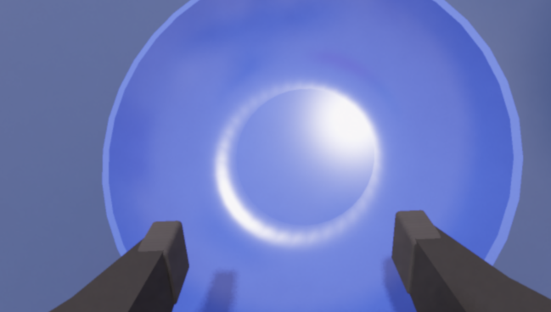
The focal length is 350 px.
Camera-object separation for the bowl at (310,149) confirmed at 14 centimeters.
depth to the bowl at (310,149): 14 centimeters
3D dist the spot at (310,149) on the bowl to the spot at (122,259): 8 centimeters
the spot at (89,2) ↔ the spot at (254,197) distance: 14 centimeters
